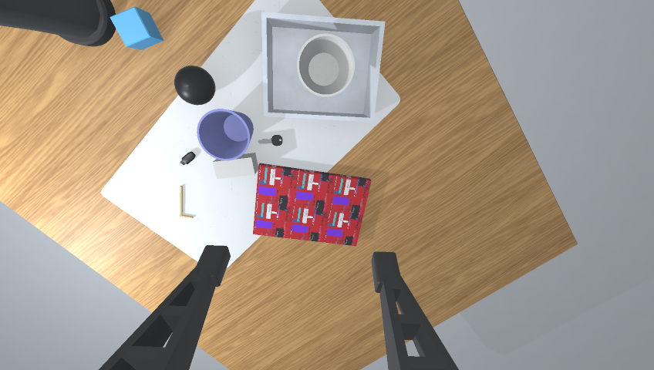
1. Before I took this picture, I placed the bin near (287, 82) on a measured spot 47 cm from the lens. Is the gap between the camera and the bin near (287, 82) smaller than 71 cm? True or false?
True.
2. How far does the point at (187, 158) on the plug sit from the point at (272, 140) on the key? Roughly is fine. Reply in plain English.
The 3D distance between the point at (272, 140) on the key and the point at (187, 158) on the plug comes to 16 cm.
